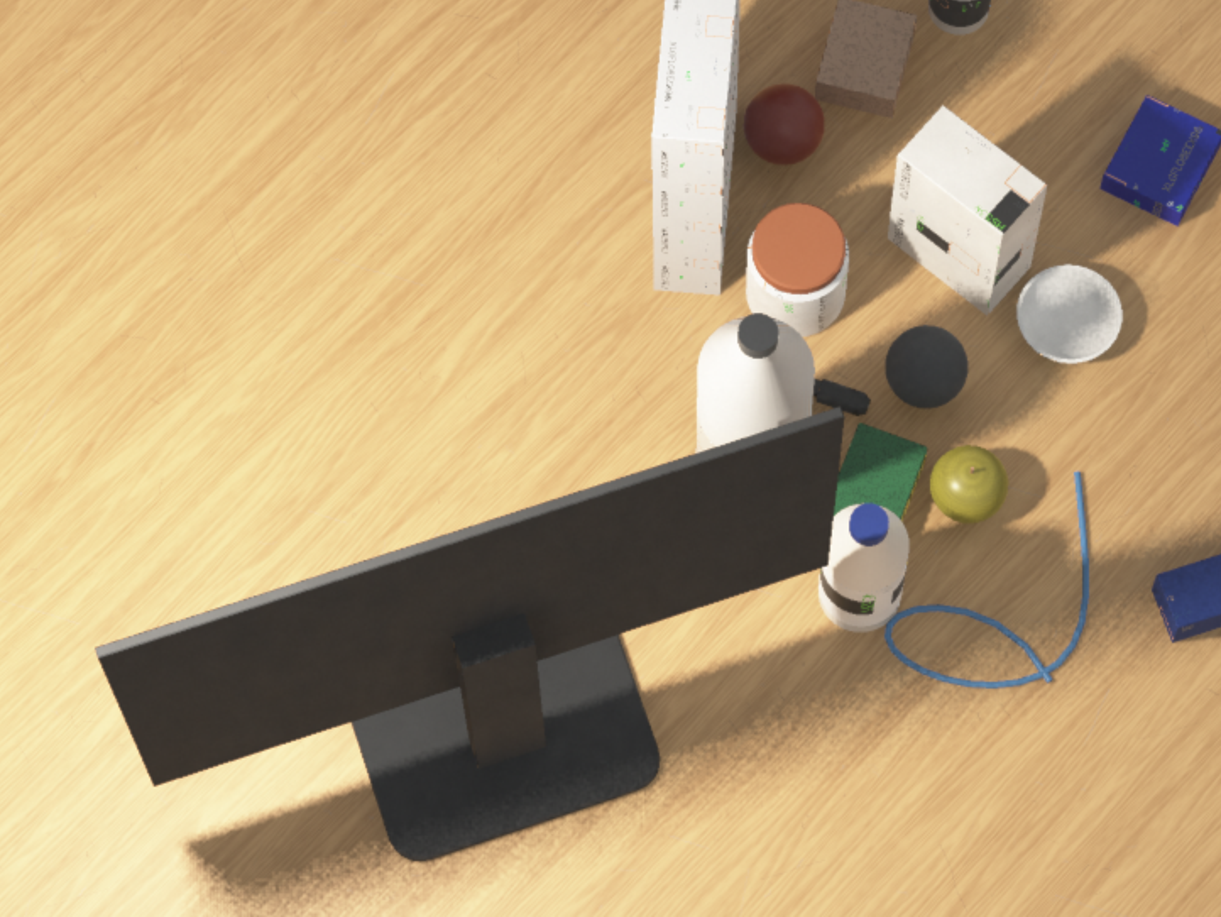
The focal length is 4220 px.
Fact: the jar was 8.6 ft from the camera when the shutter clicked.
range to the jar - 8.6 ft
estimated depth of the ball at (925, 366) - 8.6 ft
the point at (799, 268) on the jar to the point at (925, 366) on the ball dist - 0.3 ft
